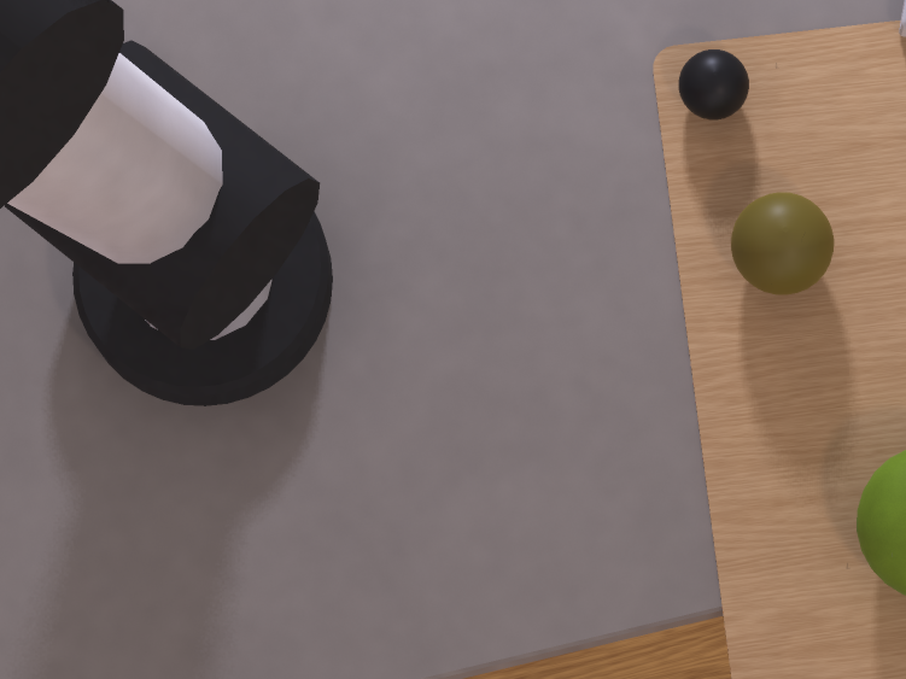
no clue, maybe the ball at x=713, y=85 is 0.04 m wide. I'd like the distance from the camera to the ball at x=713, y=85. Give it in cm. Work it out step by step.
Actual size ~ 3.8 cm
Endpoints: (679, 85), (748, 85)
Apparent size = 748 - 679 = 69 px
Focal length ~ 2960 px
Depth = focal length * actual size / apparent size = 2960 * 3.8 / 69 = 163.0 cm
